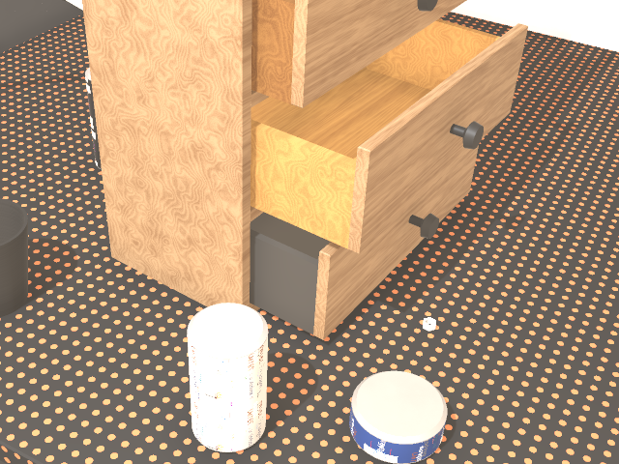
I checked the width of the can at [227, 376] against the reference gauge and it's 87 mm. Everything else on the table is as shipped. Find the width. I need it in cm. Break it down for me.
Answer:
Actual size = 8.7 cm (from the question)
There's nothing to calculate: the width is 8.7 cm.
